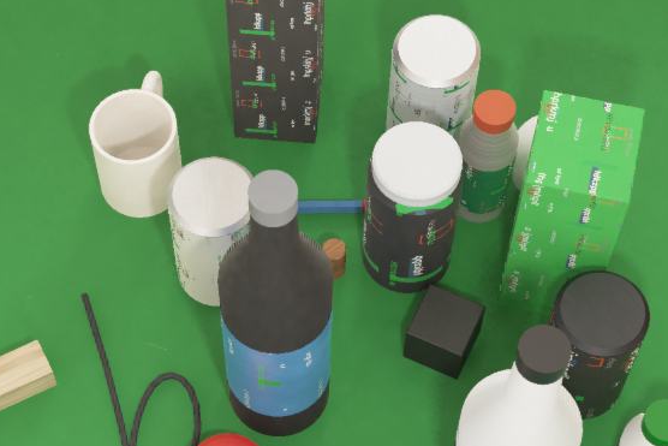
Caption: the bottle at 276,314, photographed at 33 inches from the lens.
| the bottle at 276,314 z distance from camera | 33 inches |
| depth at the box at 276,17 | 37 inches |
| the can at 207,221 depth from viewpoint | 37 inches |
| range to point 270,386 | 36 inches |
